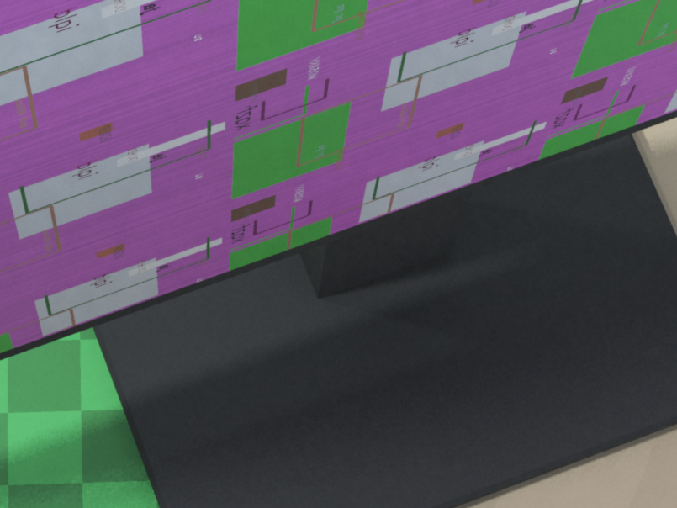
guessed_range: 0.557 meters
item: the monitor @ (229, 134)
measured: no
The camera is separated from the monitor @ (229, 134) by 0.701 meters.
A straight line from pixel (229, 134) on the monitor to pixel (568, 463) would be 0.299 meters long.
